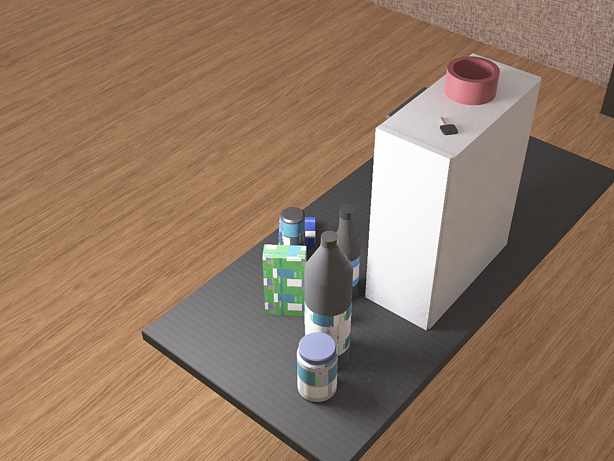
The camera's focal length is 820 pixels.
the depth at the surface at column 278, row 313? 1.7m.
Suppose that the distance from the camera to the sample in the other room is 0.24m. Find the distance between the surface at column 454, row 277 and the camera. 1.7m.
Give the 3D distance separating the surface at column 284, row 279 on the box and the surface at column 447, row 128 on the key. 0.4m.
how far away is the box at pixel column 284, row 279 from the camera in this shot 1.6m.
